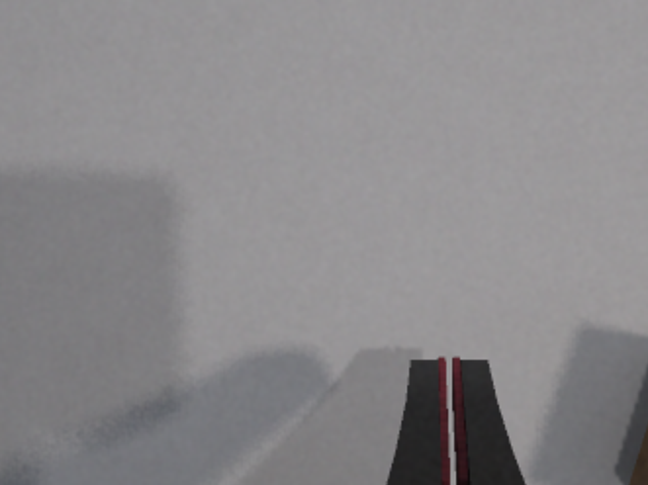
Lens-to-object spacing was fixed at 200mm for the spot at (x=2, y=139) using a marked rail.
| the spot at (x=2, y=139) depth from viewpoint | 200mm |
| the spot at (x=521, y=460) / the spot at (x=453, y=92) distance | 88mm |
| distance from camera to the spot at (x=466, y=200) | 209mm |
